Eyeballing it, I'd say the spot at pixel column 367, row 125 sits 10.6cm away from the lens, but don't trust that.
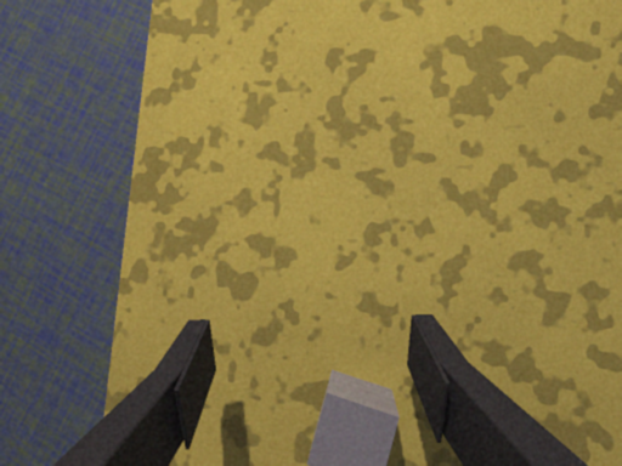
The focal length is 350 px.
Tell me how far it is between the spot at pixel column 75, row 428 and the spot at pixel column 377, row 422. 12.9cm
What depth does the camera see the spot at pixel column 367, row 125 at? 14.3cm
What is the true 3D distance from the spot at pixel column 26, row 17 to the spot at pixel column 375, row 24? 16.4cm
